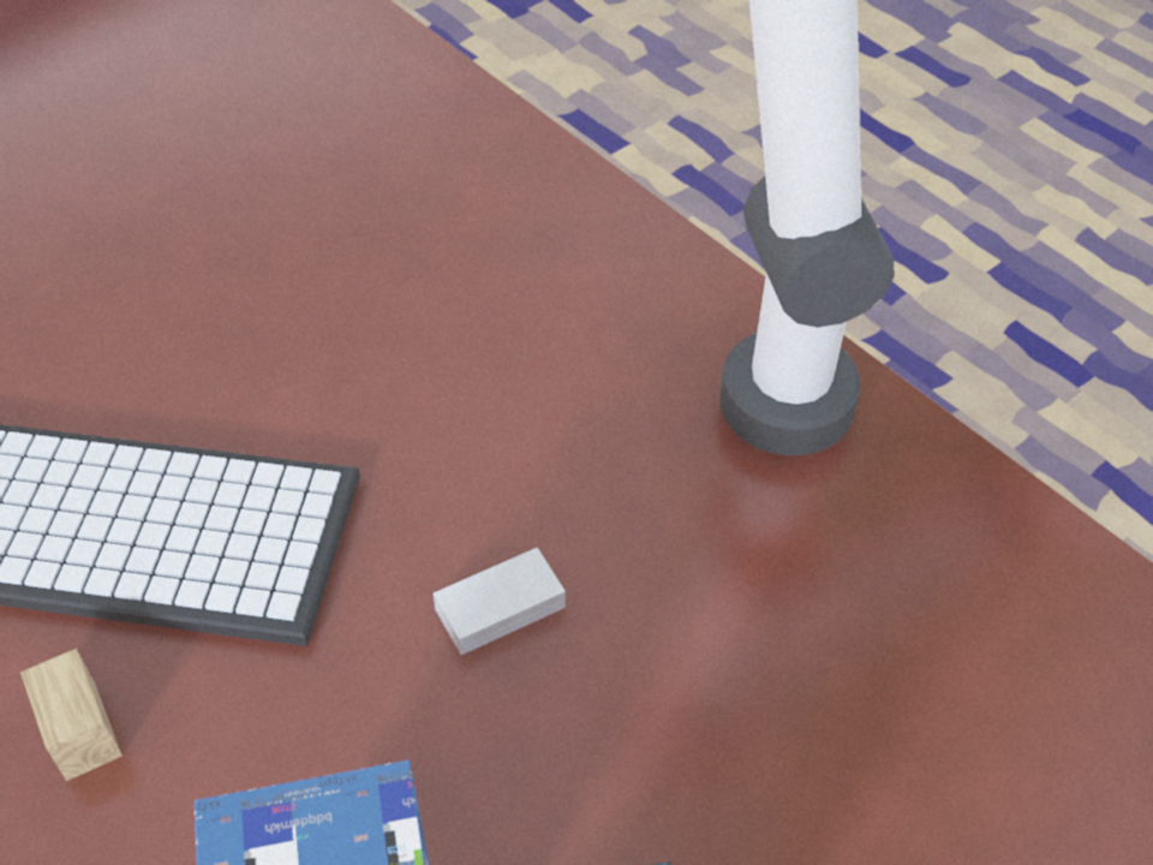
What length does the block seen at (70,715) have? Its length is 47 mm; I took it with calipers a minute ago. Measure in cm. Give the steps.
True size = 4.7 cm (as stated)
There's nothing to calculate: the length is 4.7 cm.
